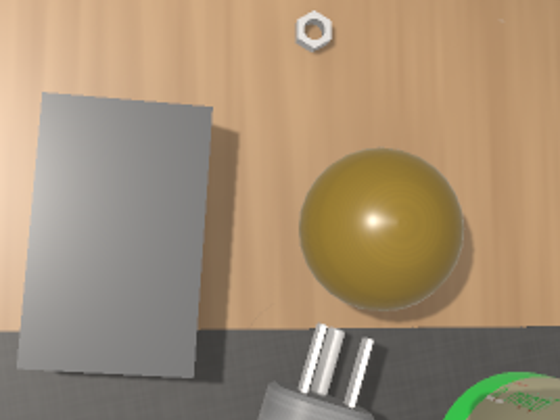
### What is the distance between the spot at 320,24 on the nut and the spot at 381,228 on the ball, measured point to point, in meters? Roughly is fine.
0.07 meters

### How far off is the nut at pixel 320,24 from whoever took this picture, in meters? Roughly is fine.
0.24 meters

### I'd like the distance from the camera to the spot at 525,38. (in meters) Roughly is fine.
0.25 meters

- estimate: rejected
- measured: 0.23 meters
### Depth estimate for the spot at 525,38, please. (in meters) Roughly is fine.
0.23 meters

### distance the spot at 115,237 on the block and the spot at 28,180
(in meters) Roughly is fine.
0.03 meters

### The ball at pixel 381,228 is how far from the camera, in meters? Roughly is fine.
0.18 meters

